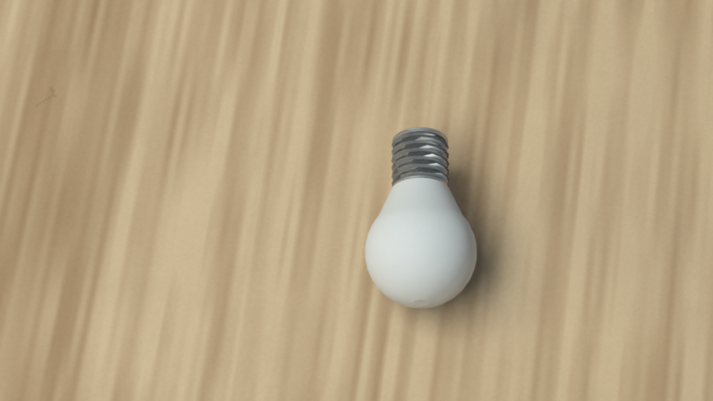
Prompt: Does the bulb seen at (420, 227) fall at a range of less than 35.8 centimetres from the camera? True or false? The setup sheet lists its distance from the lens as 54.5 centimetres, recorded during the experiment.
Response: false

